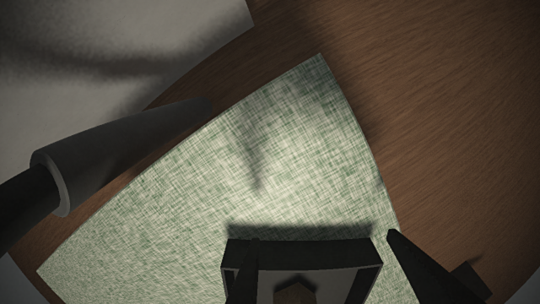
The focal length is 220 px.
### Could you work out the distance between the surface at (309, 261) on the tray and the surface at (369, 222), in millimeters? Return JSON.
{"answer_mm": 70}

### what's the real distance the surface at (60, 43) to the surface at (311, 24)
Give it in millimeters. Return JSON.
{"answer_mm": 737}

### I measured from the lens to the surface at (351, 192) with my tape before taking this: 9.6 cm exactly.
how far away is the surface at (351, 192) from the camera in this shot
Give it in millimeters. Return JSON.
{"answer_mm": 96}

